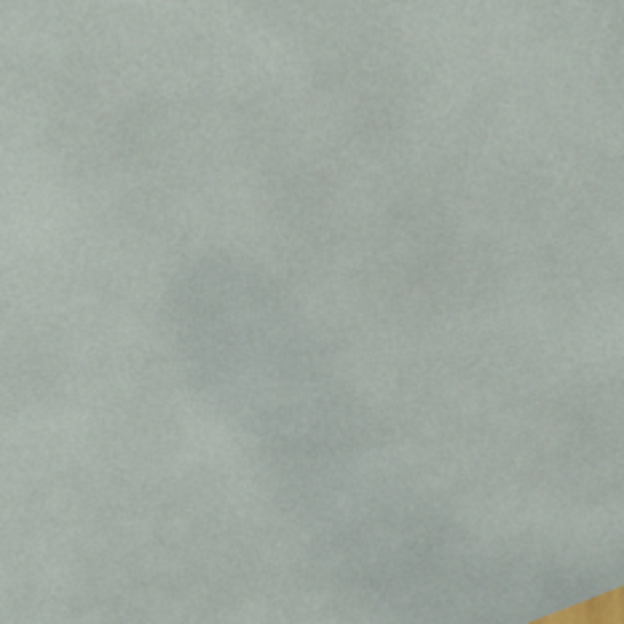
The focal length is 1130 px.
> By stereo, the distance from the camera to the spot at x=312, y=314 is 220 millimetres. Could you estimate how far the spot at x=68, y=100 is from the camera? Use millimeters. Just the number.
180
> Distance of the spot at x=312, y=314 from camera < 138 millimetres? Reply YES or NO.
NO
